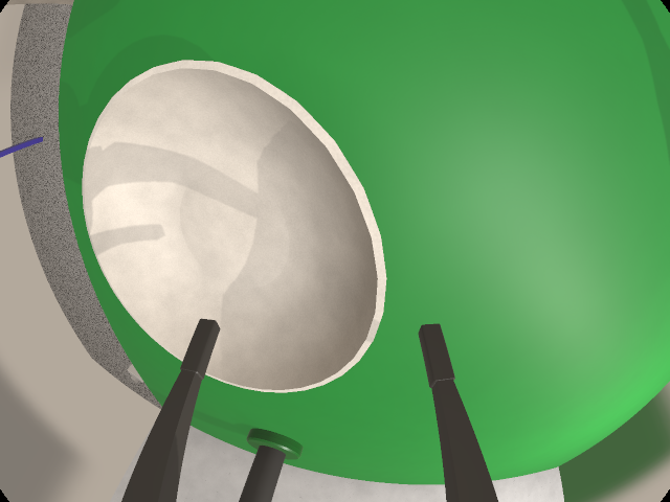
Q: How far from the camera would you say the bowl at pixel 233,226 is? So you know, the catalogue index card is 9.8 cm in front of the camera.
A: Approx. 13.8 cm
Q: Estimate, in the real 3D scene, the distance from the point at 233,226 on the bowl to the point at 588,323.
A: Approx. 27.4 cm
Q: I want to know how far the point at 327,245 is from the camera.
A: Approx. 12 cm
